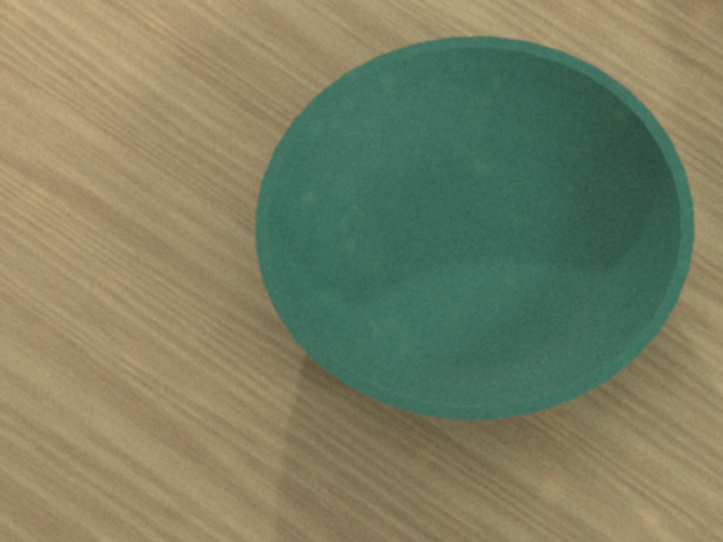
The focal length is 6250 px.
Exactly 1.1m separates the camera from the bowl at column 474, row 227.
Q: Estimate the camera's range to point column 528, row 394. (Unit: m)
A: It's 1.08m away.
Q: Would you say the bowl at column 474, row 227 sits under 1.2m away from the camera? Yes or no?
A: Yes.
